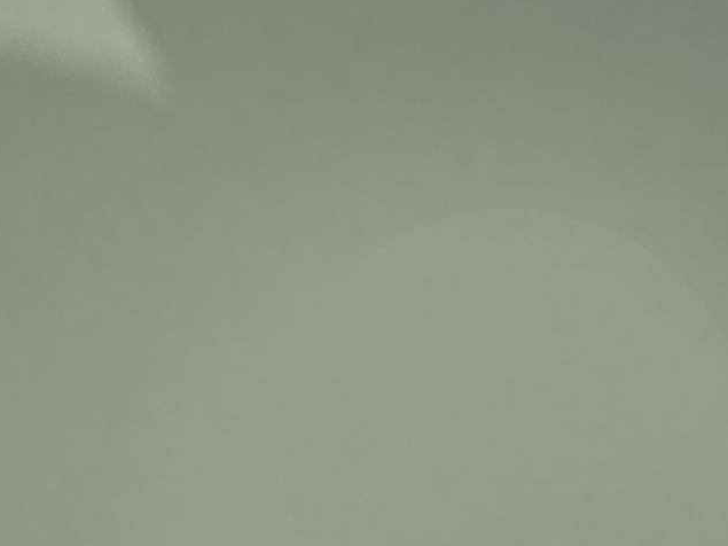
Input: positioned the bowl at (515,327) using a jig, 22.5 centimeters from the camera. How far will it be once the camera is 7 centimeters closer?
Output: 15.5 centimeters
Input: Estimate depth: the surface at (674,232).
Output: 22.6 centimeters
